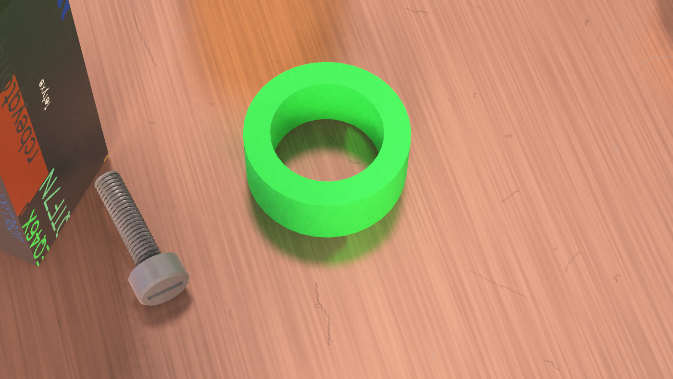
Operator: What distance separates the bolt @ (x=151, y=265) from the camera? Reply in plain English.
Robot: About 362 millimetres from the camera.
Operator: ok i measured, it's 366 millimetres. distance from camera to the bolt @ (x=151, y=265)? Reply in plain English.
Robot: The depth is 366 millimetres.
